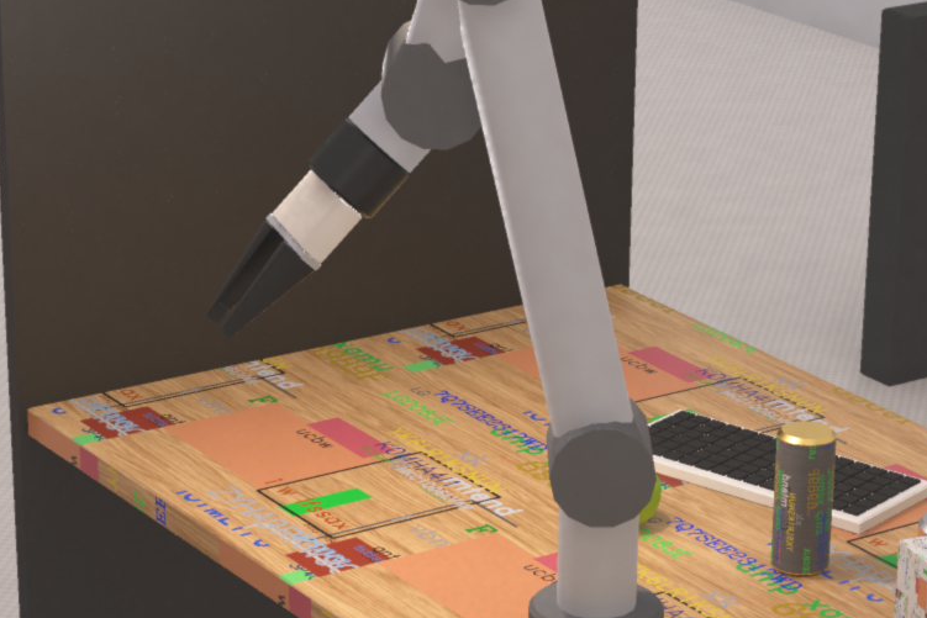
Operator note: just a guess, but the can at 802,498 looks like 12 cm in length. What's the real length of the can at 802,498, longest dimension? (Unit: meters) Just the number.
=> 0.14
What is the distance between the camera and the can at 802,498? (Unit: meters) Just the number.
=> 2.98
